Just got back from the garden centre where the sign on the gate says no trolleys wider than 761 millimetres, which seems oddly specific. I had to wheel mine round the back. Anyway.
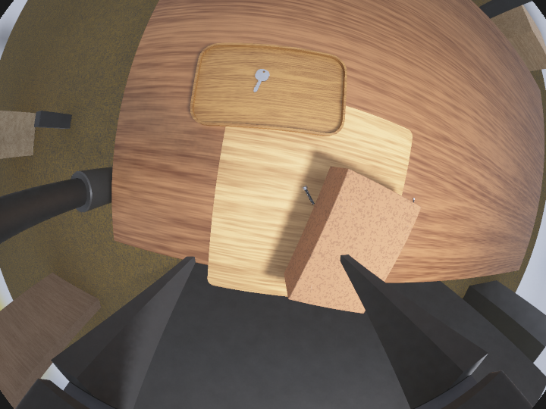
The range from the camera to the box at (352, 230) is 270 millimetres.
